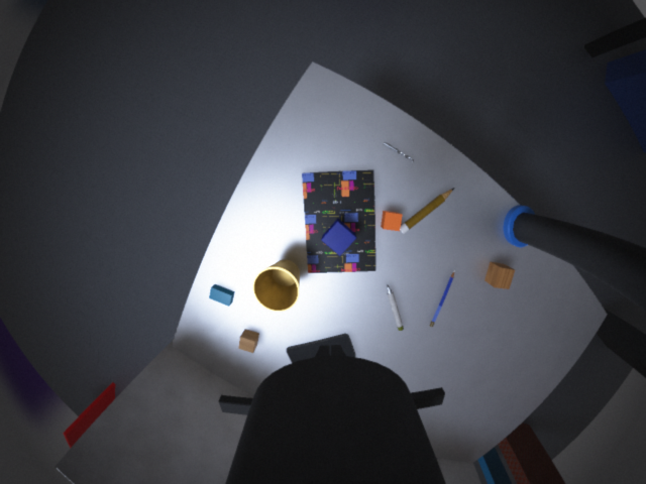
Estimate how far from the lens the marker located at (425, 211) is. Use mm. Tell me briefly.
454 millimetres or so.
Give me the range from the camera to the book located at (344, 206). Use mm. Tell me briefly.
About 469 millimetres.
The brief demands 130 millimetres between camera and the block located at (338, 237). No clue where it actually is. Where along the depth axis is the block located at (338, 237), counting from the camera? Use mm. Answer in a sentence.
The camera is 438 millimetres from the block located at (338, 237).
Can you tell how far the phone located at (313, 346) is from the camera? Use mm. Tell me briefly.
Roughly 537 millimetres from the viewpoint.
